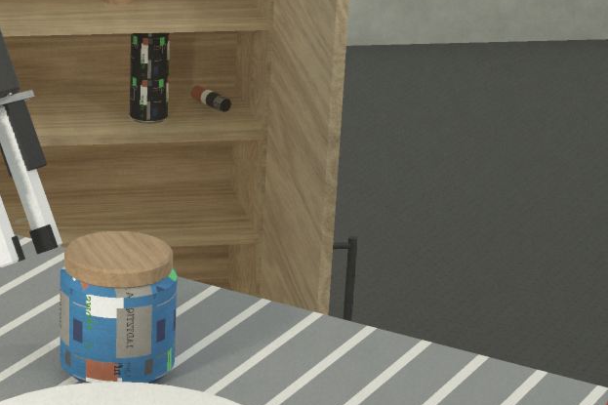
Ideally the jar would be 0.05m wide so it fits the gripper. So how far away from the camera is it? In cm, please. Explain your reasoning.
Physical size ≈ 8.8 cm
Endpoints: (60, 307), (176, 307)
Size in pixels = 176 - 60 = 116 px
Focal length ≈ 1900 px
Distance = focal length · physical size / size in pixels = 1900 · 8.8 / 116 = 144.1 cm
